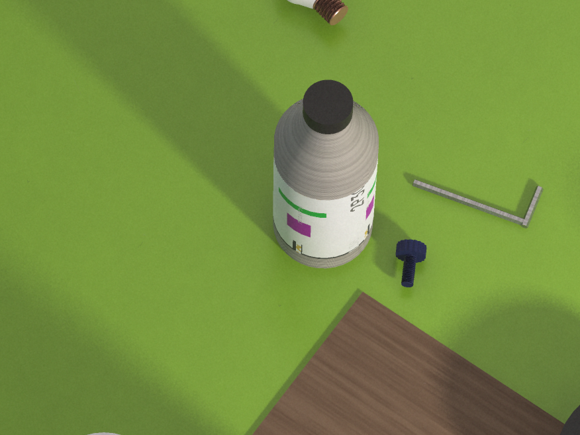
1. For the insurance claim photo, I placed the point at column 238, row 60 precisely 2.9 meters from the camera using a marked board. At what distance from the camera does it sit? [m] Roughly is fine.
2.9 meters.
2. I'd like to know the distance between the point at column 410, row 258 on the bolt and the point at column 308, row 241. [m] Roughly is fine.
~0.1 meters.
